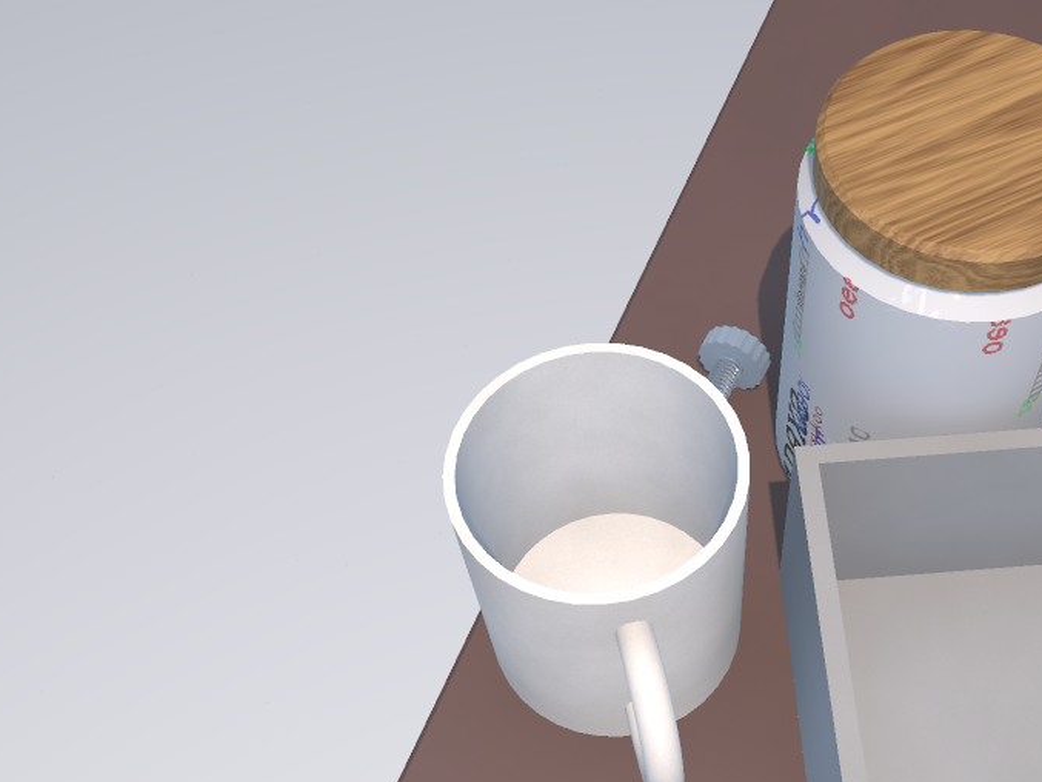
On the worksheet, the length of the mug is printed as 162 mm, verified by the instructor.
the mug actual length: 162 mm
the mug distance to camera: 603 mm
